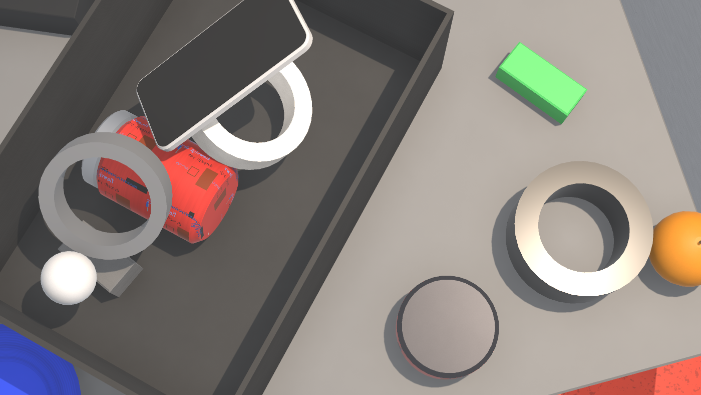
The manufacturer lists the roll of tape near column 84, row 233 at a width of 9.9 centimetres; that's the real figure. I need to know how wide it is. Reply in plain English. 9.9 centimetres
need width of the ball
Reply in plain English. 4.2 centimetres
